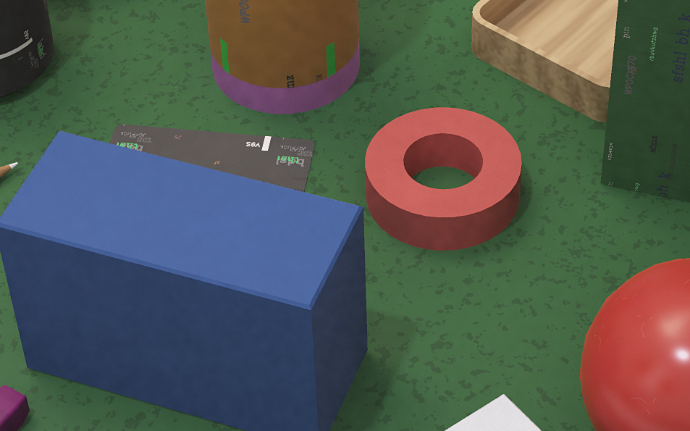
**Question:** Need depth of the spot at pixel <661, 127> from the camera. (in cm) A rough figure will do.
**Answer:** I'd estimate 75cm.

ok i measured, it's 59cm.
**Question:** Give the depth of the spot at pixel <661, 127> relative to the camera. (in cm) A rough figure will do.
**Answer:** Depth: 59cm.

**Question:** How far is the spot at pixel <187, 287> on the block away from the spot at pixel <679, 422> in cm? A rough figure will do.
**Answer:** Straight line: 13cm.

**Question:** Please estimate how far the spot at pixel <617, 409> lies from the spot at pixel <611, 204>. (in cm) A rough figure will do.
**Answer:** Straight line: 12cm.

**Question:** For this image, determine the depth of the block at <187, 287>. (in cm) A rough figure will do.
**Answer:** It's 51cm away.

